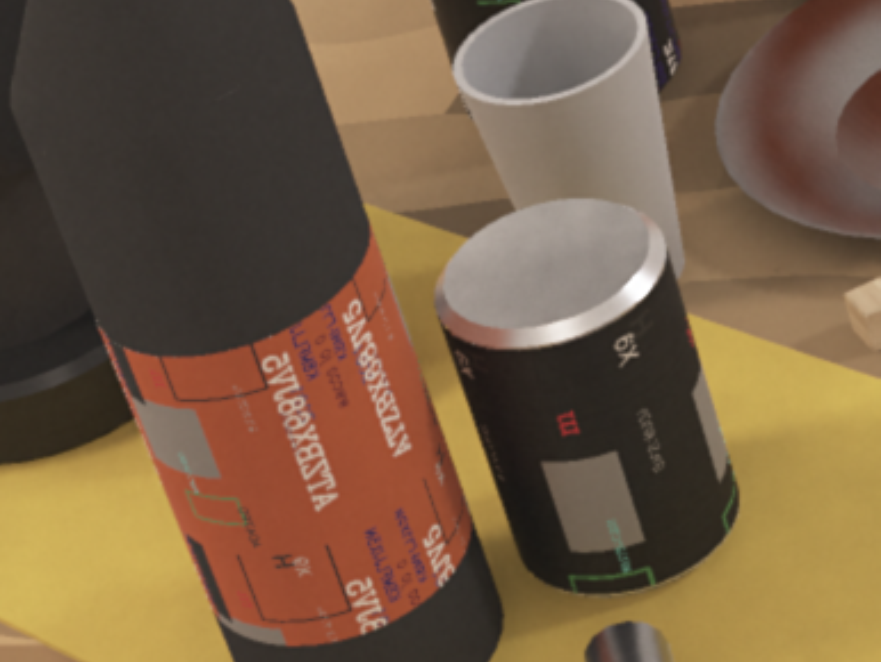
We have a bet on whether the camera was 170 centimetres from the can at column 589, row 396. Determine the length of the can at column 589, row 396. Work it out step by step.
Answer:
Distance from the camera ≈ 123.8 cm
Endpoints: (528, 209), (654, 588)
Size in pixels = sqrt((654 - 528)^2 + (588 - 209)^2) = 399 px
Focal length ≈ 3920 px
True size = distance from the camera * size in pixels / focal length = 123.8 * 399 / 3920 = 12.6 cm
